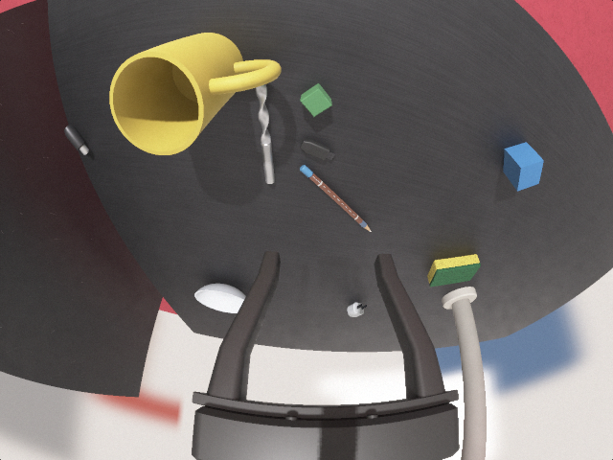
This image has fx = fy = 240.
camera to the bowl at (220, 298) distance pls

Somewhere near 505 millimeters.

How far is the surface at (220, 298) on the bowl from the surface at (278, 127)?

I get 427 millimeters.

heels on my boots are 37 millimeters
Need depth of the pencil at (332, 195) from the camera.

I'd say 257 millimeters.

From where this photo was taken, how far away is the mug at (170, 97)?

154 millimeters from the camera.

